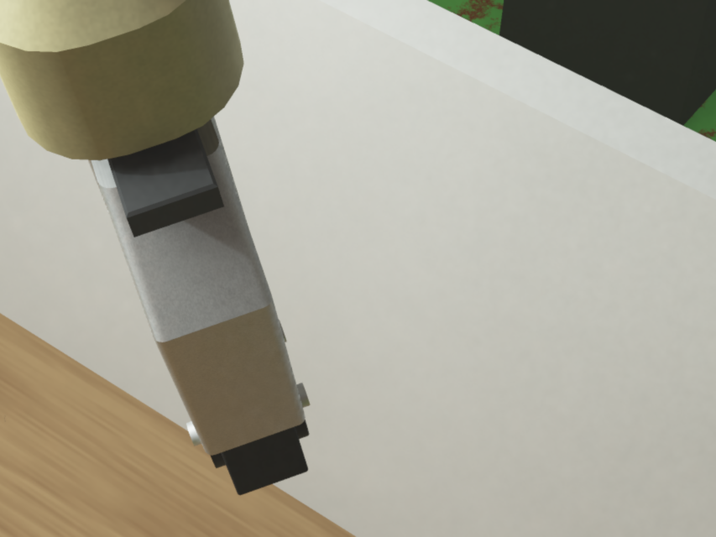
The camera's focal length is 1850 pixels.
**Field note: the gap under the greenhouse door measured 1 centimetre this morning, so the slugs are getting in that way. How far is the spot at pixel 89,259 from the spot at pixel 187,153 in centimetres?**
45.2 centimetres

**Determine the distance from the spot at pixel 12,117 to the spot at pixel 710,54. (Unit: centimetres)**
126.6 centimetres

